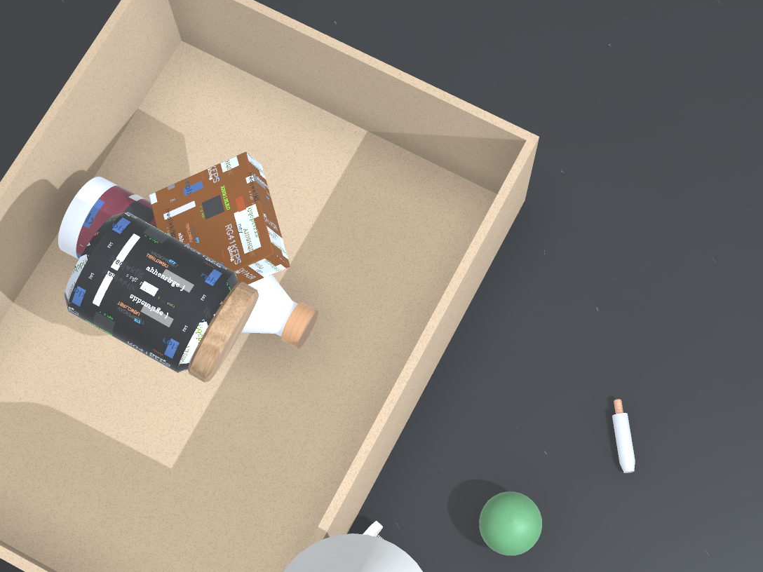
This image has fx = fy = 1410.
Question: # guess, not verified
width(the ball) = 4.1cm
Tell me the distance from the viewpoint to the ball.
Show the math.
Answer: True size ≈ 4.2 cm
Opposite edges: (488, 501), (532, 545)
Apparent size = √((532 − 488)² + (545 − 501)²) = 62 px
Depth = focal length × true size / apparent size = 1410 × 4.2 / 62 = 95.5 cm
